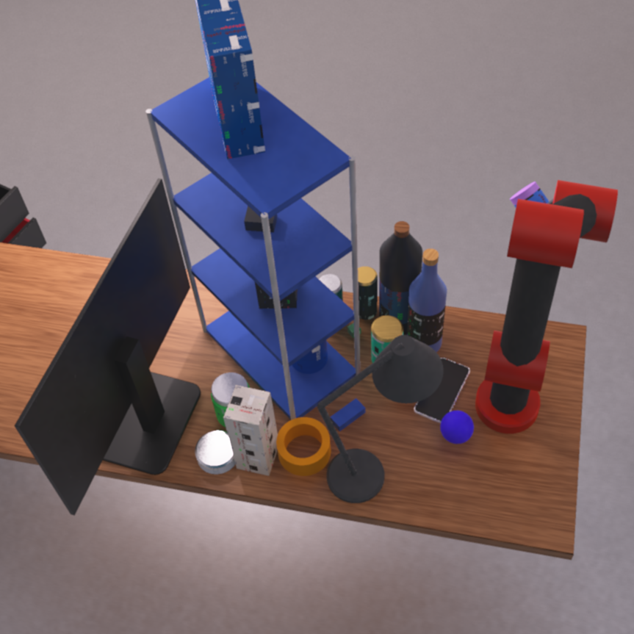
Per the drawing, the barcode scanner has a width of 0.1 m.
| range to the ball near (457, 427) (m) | 1.86 |
